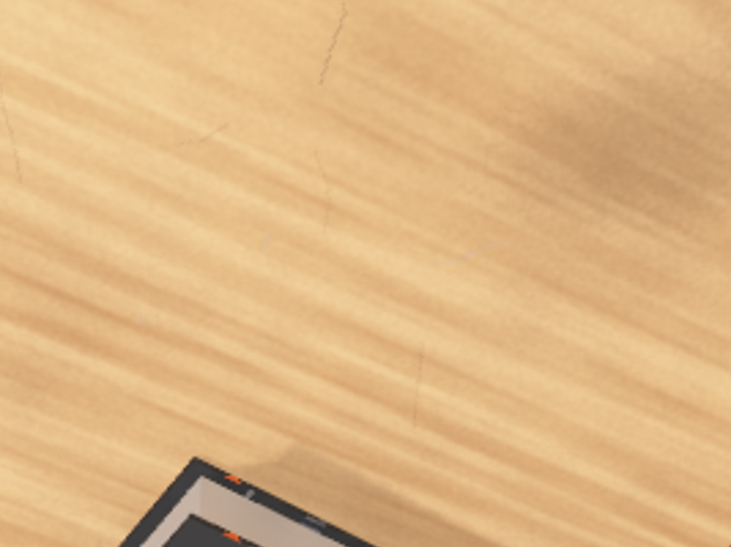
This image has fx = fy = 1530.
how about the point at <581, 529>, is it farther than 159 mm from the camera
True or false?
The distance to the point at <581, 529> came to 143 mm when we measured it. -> false
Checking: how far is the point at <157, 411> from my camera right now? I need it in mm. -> about 133 mm
